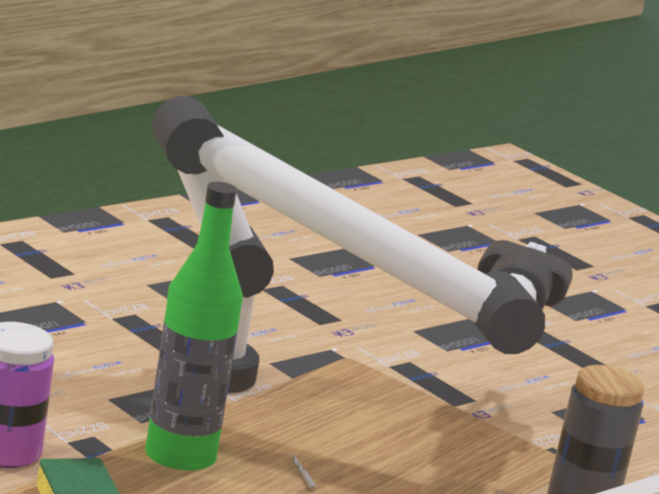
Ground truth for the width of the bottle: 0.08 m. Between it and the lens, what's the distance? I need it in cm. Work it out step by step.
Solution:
True size ≈ 8.0 cm (given)
Opposite edges: (163, 320), (237, 331)
Size in the image = sqrt((237 - 163)^2 + (331 - 320)^2) = 75 px
Focal length ≈ 2260 px
Distance = focal length * true size / size in the image = 2260 * 8.0 / 75 = 241.1 cm
